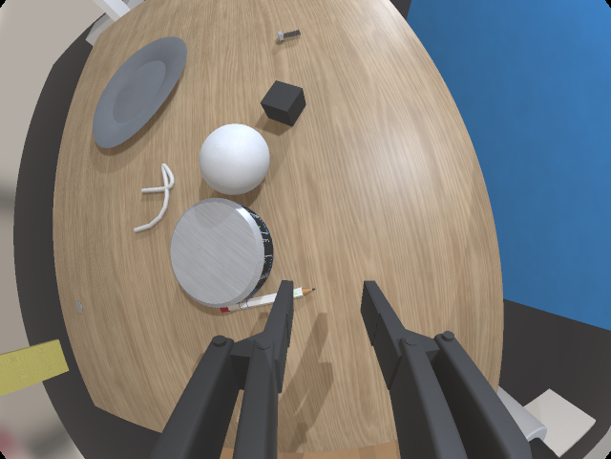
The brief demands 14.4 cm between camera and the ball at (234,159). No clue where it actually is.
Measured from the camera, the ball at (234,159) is 14.8 cm away.
